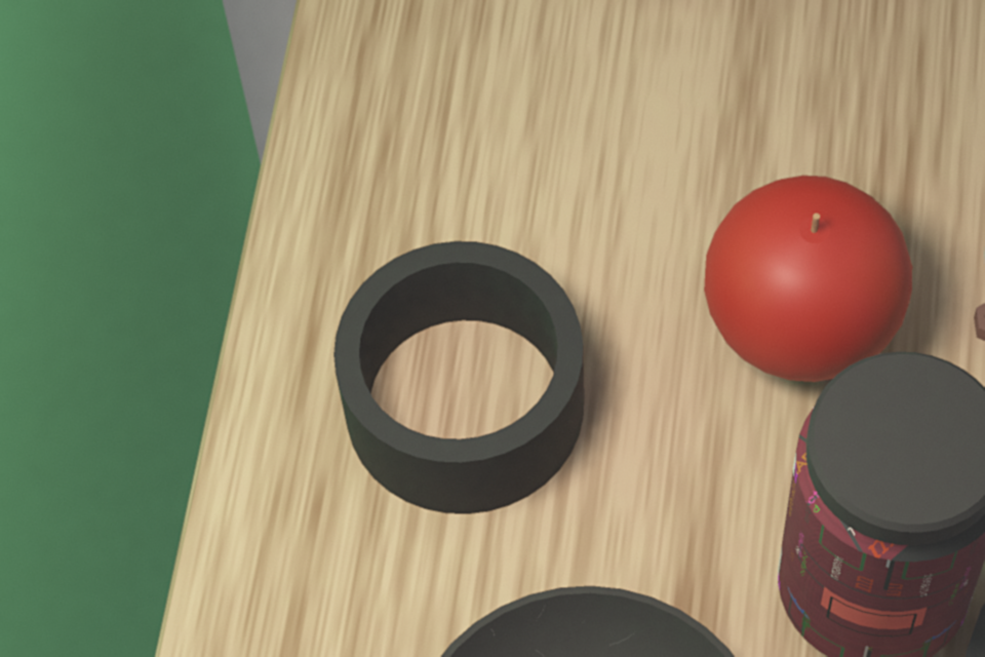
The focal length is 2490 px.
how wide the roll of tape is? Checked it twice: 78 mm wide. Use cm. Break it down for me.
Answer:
Actual size = 7.8 cm, as given
Answer: 7.8 cm
